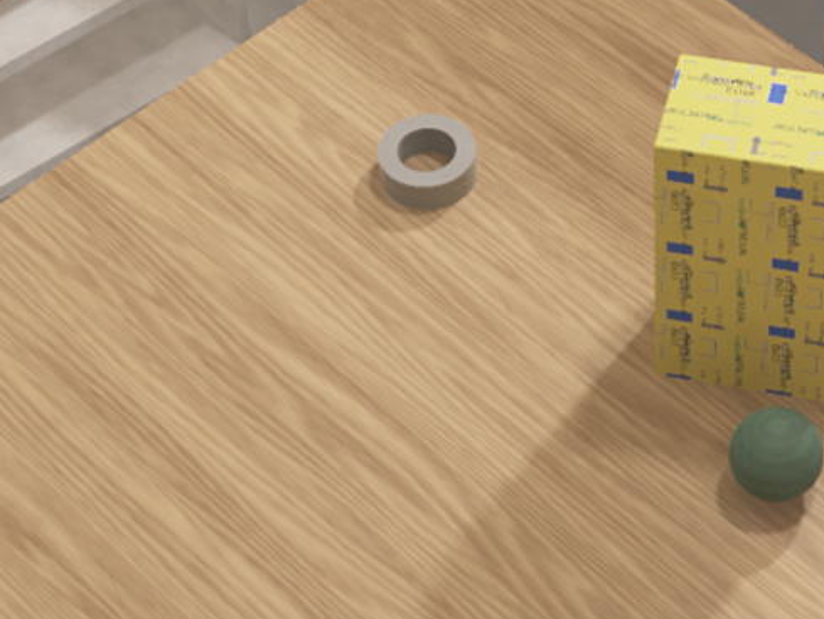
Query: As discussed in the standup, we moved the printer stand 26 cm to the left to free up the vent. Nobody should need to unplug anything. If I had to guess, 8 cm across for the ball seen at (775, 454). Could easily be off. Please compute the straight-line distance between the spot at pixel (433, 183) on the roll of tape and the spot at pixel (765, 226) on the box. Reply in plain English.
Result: The straight-line distance between the spot at pixel (433, 183) on the roll of tape and the spot at pixel (765, 226) on the box is 24 cm.
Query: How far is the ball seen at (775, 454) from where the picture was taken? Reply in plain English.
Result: The z-distance from the camera to the ball seen at (775, 454) is 132 cm.
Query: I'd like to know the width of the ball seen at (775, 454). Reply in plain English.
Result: The width across the ball seen at (775, 454) works out to 4 cm.
